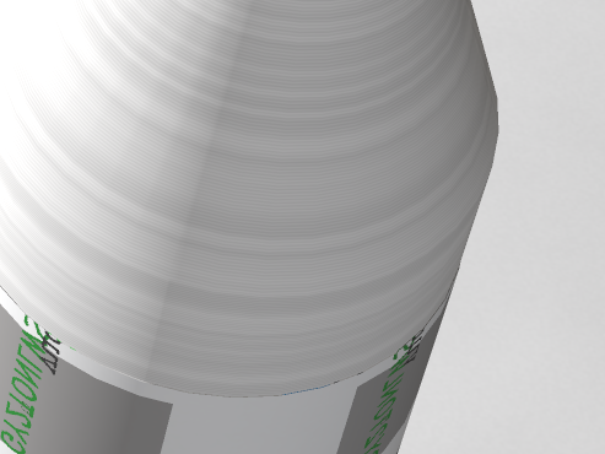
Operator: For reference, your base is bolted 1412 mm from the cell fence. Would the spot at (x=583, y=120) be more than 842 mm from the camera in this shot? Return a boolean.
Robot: false
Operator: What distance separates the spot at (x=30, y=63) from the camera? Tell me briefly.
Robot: 389 mm or so.
